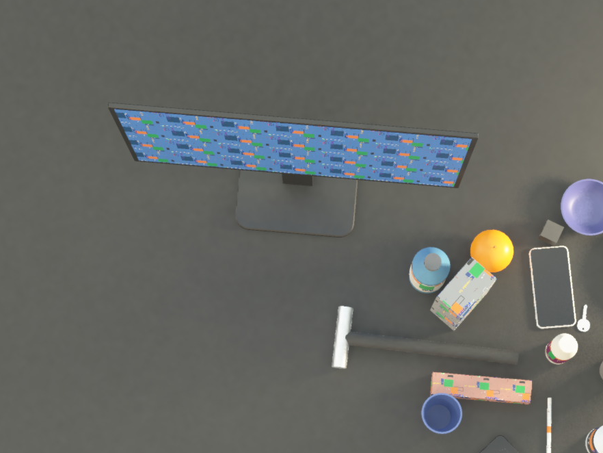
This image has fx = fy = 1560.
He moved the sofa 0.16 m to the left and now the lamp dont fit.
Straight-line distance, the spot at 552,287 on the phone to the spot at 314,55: 0.62 m.
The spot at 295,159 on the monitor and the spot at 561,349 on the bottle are 0.57 m apart.
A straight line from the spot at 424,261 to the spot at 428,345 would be 0.18 m long.
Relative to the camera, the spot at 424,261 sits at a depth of 2.72 m.
